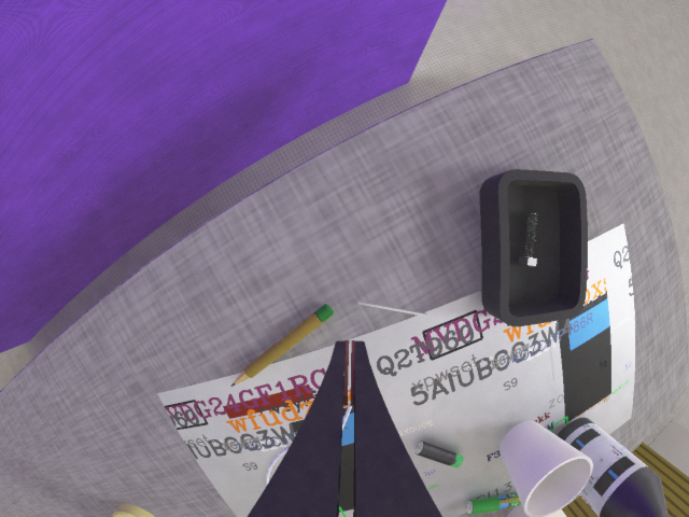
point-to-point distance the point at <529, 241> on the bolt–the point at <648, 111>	140.2 centimeters.
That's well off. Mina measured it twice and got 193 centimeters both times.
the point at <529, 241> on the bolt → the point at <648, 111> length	193 centimeters.
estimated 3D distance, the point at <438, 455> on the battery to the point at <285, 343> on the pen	24.4 centimeters.
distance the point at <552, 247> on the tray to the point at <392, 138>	23.6 centimeters.
